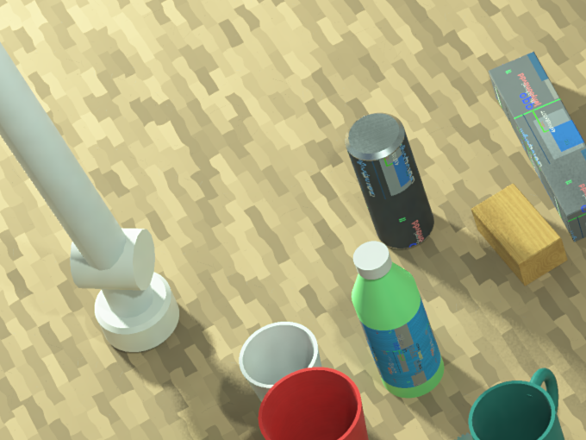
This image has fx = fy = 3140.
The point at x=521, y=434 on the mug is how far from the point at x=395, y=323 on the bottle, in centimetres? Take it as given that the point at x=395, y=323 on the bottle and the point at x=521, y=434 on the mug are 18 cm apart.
No need to estimate: it's 18 cm.
